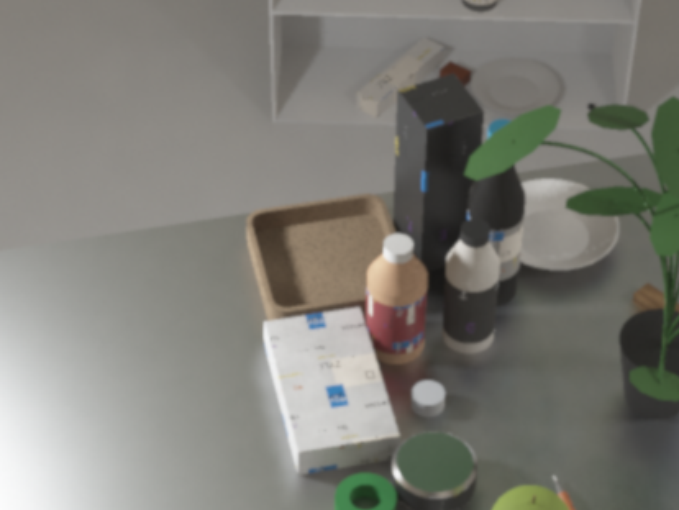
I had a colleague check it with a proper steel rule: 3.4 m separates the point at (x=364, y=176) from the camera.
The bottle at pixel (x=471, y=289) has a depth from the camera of 2 m.
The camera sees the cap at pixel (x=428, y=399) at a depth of 2 m.
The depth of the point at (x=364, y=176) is 3.4 m.
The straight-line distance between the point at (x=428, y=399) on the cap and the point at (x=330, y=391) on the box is 0.1 m.
